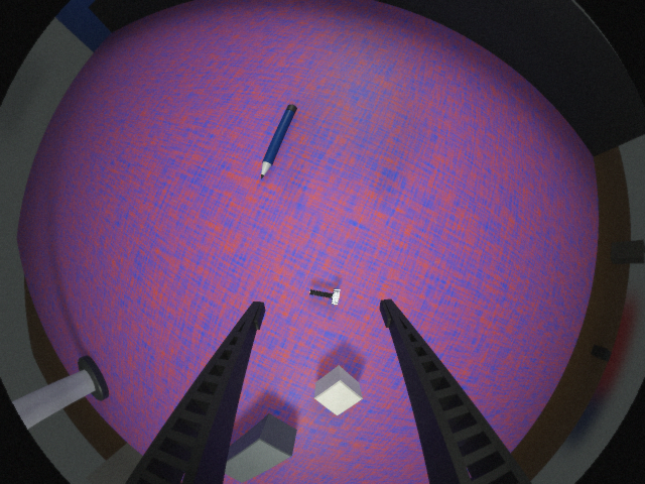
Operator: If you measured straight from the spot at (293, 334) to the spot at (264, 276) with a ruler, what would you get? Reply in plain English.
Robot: I get 59 mm.
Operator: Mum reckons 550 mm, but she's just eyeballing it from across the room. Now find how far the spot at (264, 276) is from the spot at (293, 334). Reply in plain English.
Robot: Roughly 59 mm in a straight line.
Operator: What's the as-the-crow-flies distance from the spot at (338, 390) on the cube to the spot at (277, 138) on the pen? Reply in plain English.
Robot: Around 233 mm, point to point.
